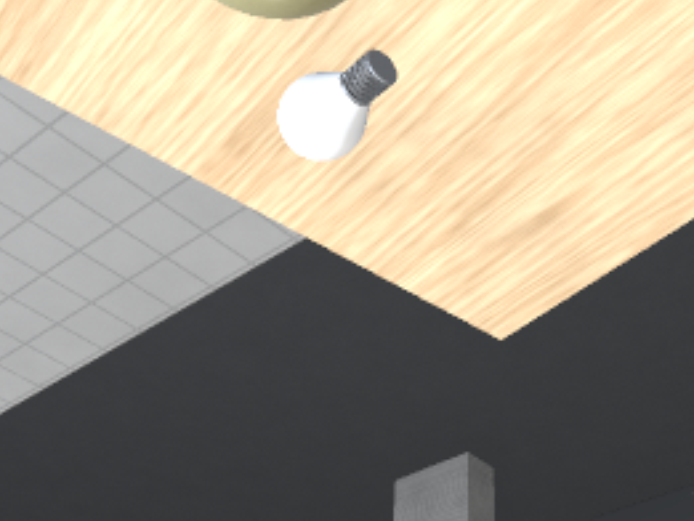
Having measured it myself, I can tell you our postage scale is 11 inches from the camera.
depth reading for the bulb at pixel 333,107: 12.3 inches
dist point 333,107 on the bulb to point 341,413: 72.4 inches
